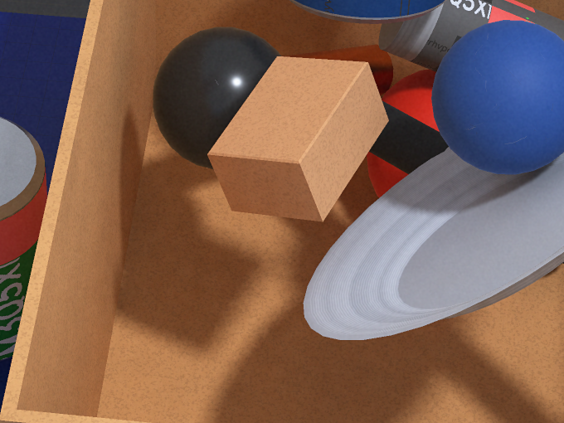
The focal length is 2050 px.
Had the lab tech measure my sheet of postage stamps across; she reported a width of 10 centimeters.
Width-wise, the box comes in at 5.8 centimeters.
